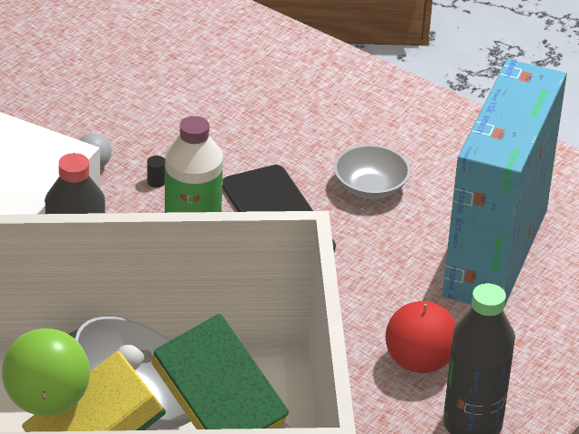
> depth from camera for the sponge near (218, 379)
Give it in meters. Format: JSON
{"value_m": 2.09}
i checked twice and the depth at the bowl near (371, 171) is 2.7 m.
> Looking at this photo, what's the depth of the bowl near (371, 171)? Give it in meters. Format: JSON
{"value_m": 2.7}
